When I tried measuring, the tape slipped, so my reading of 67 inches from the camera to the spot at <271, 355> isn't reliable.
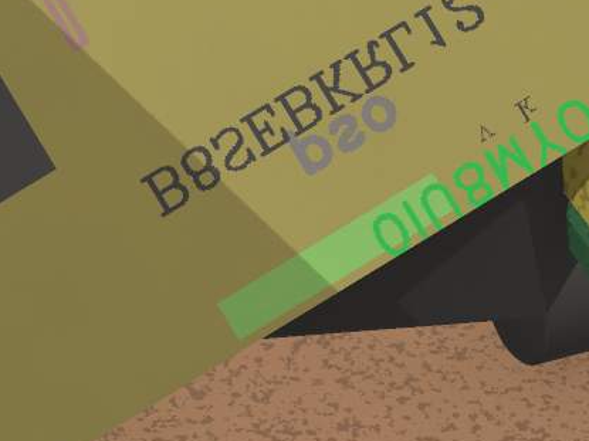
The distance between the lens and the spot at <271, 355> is 22 inches.
